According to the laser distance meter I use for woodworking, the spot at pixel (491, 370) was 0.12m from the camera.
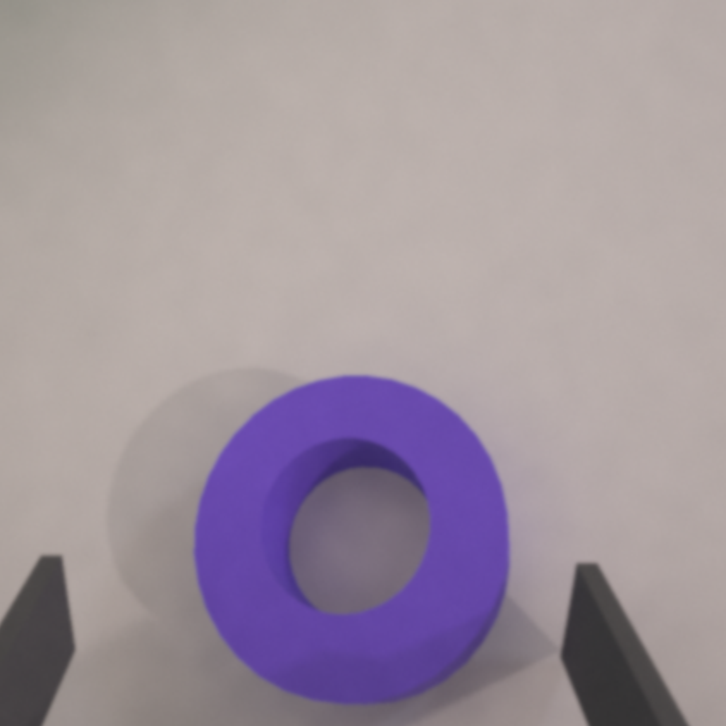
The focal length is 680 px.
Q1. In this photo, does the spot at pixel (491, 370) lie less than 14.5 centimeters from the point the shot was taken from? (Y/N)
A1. Y.

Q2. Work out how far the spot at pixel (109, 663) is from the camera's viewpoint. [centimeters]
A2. It's 11.1 centimeters away.

